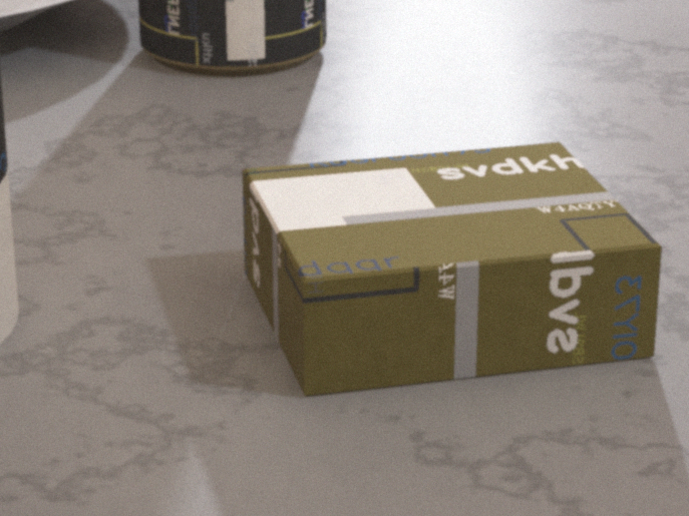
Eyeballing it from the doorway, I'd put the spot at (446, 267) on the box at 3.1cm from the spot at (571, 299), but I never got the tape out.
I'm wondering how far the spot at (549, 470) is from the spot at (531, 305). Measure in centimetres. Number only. 5.1
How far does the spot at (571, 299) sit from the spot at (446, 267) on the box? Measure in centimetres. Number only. 3.3
